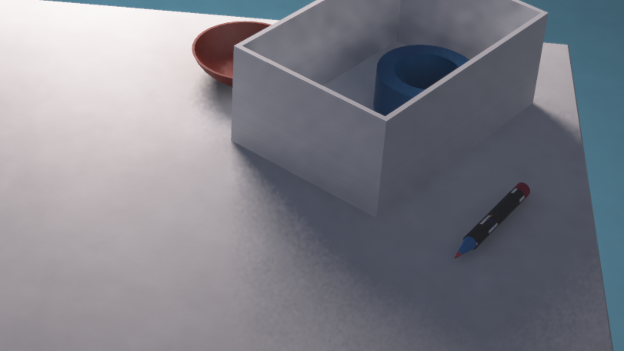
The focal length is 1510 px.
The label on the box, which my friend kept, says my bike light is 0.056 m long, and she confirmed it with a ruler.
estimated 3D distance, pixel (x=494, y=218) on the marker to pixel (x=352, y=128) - 0.17 m
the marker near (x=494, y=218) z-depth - 1.53 m
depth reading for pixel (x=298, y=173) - 1.59 m
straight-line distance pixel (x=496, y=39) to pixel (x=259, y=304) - 0.48 m
